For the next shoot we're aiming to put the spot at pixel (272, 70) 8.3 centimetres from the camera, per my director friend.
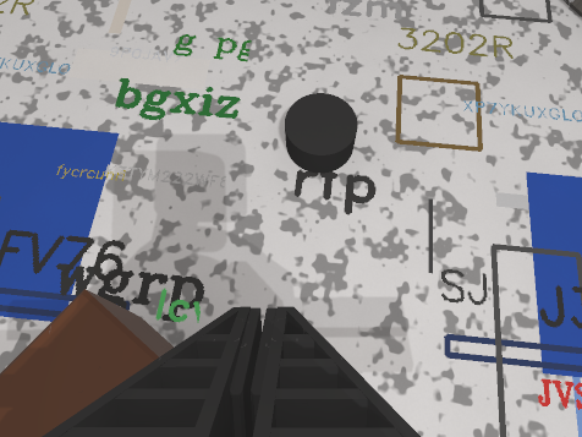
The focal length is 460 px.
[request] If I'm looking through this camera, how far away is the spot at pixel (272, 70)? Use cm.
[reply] 21
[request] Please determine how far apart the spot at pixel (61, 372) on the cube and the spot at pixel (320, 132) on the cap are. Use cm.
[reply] 11.8
